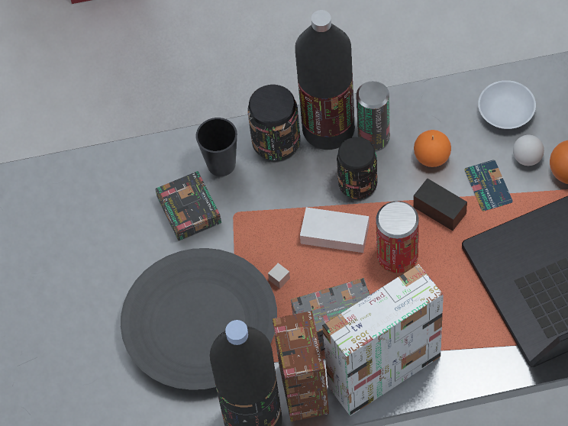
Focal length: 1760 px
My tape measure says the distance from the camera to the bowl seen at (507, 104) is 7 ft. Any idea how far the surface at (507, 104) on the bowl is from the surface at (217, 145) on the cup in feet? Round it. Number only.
1
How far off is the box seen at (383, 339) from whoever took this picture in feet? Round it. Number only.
6
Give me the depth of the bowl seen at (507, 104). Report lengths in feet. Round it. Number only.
7
